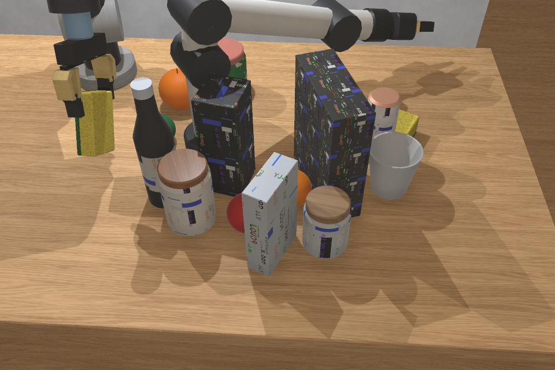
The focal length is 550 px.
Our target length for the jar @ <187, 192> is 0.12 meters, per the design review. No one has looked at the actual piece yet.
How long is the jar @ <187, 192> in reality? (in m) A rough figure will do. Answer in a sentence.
My estimate is 0.14 meters.
